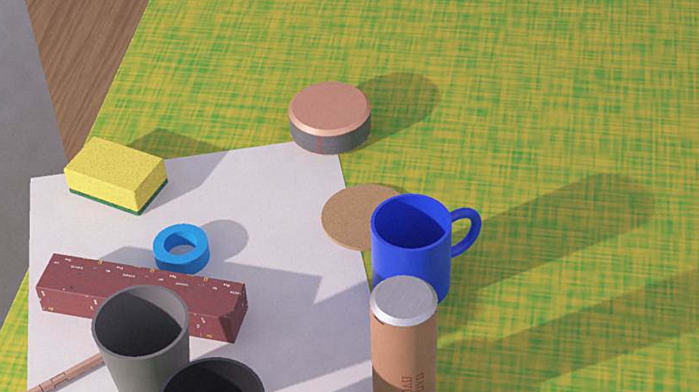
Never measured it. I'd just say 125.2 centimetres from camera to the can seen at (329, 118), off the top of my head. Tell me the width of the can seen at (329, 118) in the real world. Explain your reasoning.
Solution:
Distance: about 131.0 cm
Edges: (289, 118), (370, 118)
Apparent span = 370 - 289 = 81 px
Focal length: about 1280 px
True span = distance * apparent span / focal length = 131.0 * 81 / 1280 = 8.3 cm
